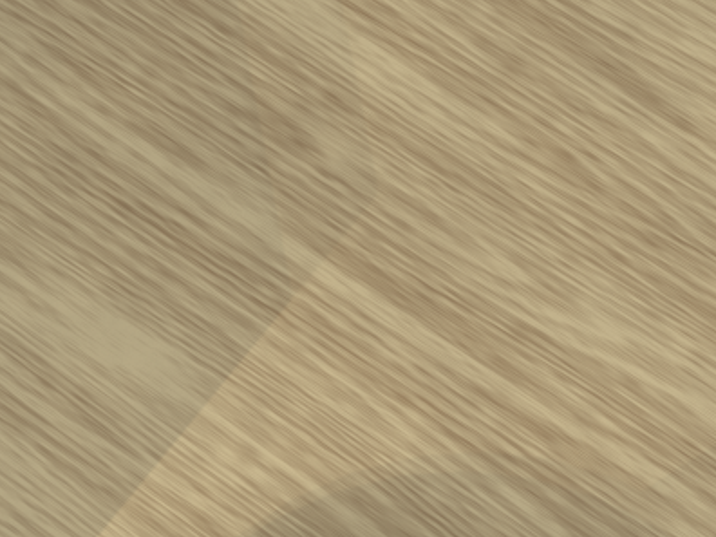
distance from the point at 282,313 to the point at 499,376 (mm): 75
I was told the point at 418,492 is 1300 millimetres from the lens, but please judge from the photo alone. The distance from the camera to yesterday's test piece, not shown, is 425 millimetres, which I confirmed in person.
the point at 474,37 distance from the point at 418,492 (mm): 149
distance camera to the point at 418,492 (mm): 846
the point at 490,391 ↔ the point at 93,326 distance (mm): 135
